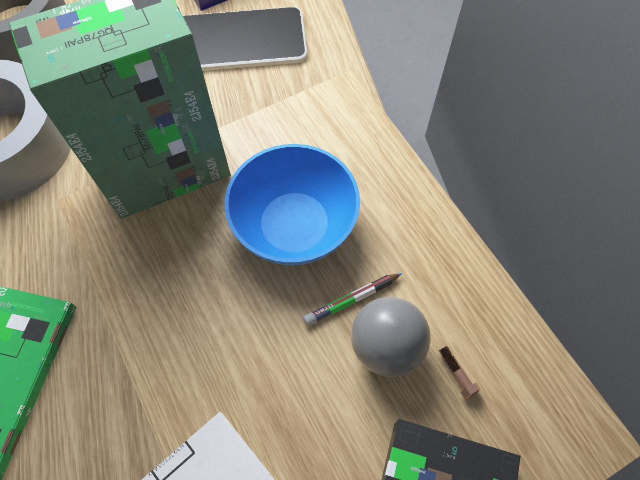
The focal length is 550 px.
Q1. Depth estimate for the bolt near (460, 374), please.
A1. 40 centimetres

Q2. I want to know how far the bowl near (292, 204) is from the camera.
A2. 47 centimetres

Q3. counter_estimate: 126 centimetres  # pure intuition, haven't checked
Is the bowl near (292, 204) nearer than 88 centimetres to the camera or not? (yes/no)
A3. yes

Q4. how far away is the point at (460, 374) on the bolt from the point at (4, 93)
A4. 46 centimetres

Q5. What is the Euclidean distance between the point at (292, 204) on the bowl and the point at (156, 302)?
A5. 14 centimetres

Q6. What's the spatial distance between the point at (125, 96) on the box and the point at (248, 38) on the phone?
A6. 22 centimetres

